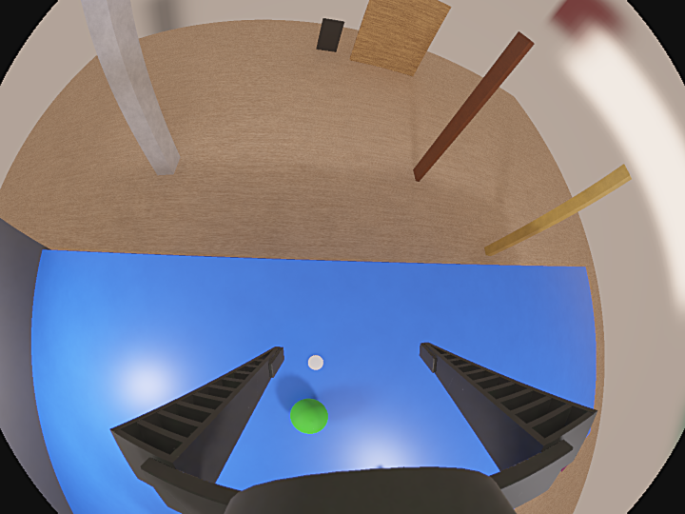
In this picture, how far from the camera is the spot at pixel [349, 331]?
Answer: approximately 15 in
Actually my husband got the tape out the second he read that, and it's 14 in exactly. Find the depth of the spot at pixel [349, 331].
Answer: 14 in
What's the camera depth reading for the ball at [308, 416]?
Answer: approximately 10.1 in
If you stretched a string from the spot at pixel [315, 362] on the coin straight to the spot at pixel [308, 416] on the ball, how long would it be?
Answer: approximately 3.4 in
